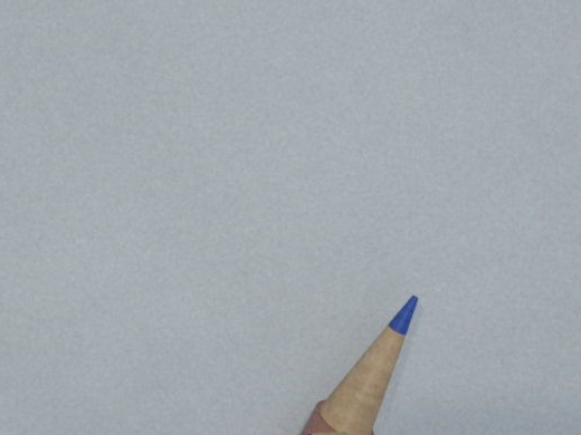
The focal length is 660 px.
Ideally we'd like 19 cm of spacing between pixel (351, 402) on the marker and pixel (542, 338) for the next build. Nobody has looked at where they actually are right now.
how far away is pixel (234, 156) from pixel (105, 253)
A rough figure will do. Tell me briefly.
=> Measured in 3D, the distance from pixel (105, 253) to pixel (234, 156) is 4 cm.
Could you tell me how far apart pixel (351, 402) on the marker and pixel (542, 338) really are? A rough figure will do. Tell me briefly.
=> From pixel (351, 402) on the marker to pixel (542, 338) it is 5 cm.
